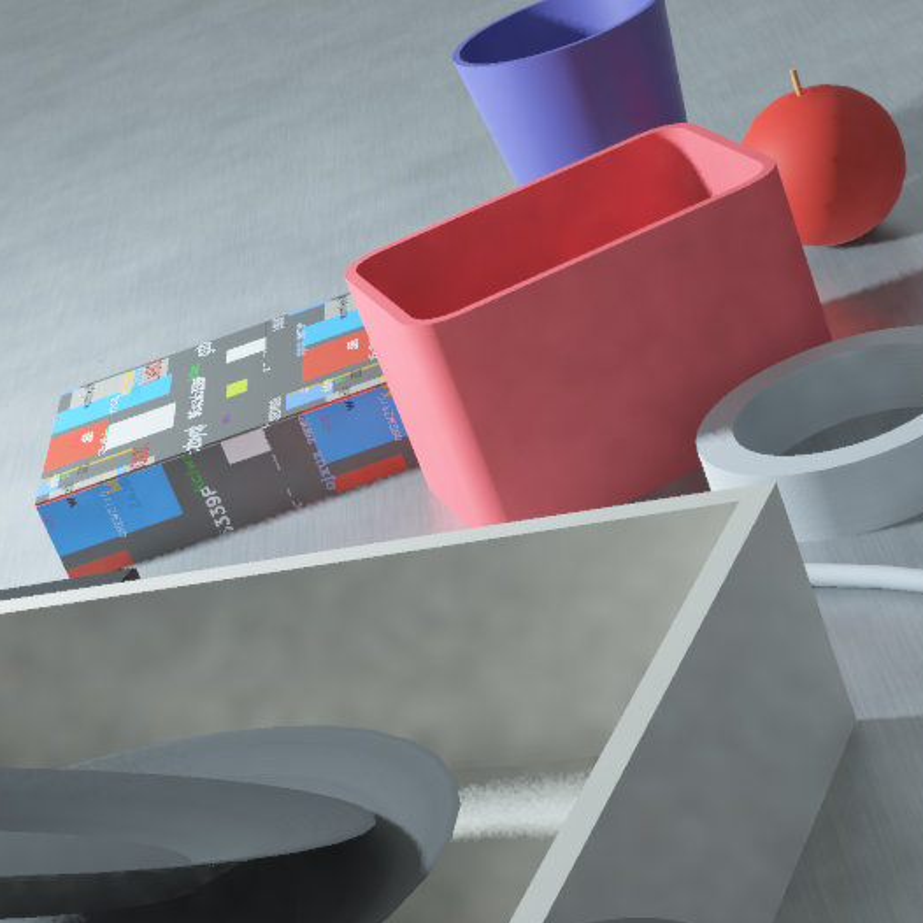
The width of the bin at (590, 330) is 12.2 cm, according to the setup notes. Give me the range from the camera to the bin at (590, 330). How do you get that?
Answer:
Physical size: about 12.2 cm (as stated)
Endpoints: (402, 418), (801, 244)
Apparent size = sqrt((801 - 402)^2 + (418 - 244)^2) = 435 px
Focal length: about 2710 px
Distance from the camera = focal length * physical size / apparent size = 2710 * 12.2 / 435 = 76.0 cm
